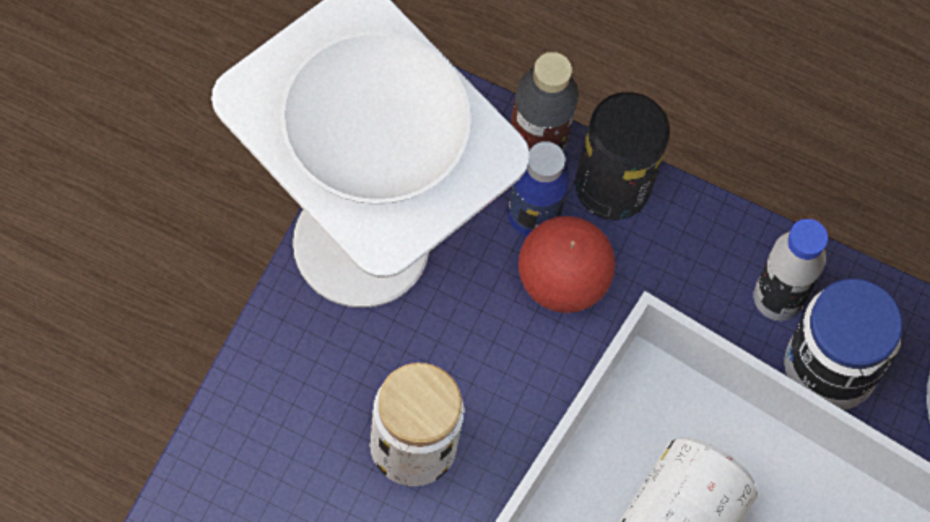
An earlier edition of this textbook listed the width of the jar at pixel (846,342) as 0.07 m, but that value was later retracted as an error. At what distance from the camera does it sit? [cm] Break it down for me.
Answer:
Real size ≈ 7.8 cm
Endpoints: (803, 314), (889, 365)
Apparent size = √((889 − 803)² + (365 − 314)²) = 100 px
Focal length ≈ 2510 px
Depth = focal length × real size / apparent size = 2510 × 7.8 / 100 = 195.8 cm
